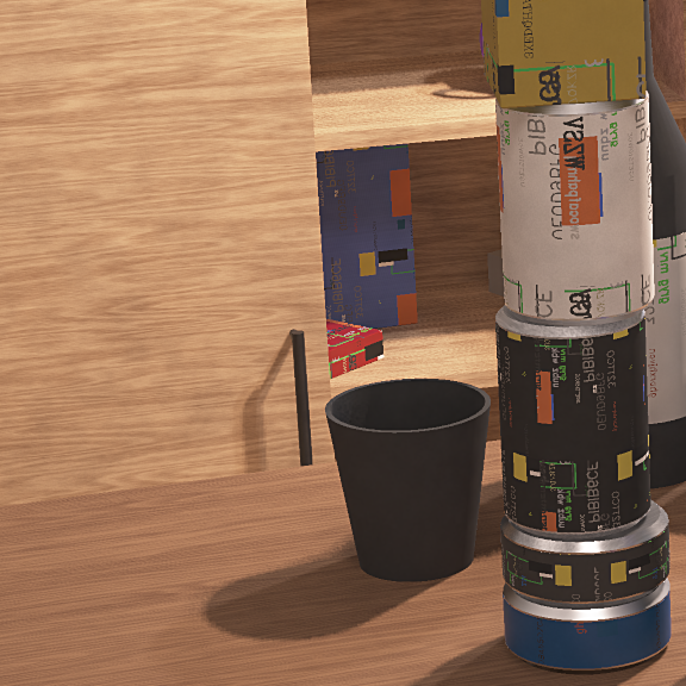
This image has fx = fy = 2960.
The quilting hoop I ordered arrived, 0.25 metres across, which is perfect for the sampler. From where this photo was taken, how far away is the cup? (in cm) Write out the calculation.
Physical size ≈ 7.6 cm
Edges: (341, 480), (481, 480)
Size in pixels = 481 - 341 = 140 px
Distance = focal length · physical size / size in pixels = 2960 · 7.6 / 140 = 160.7 cm
